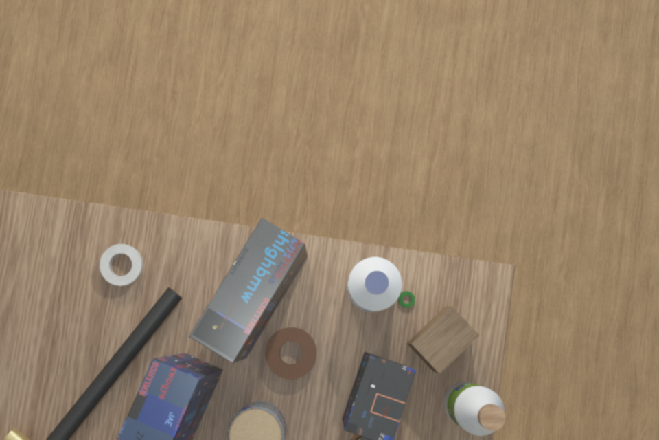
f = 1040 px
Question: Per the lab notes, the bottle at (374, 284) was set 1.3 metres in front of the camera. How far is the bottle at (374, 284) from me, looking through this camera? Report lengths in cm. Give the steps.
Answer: Distance = 130.0 cm, as given
Answer: 130.0 cm
